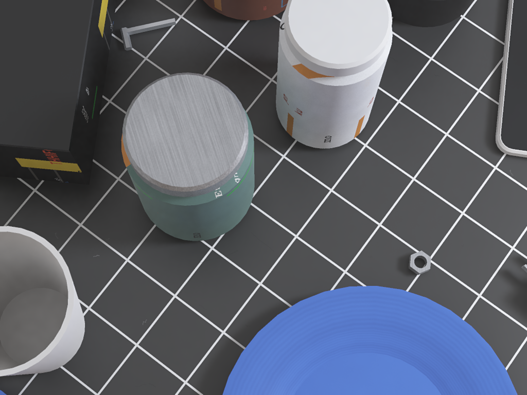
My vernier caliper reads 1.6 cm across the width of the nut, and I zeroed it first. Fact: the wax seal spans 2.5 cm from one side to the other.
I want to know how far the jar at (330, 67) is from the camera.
58.7 cm

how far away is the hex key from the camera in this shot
74.9 cm

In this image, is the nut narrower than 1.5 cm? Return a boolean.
false

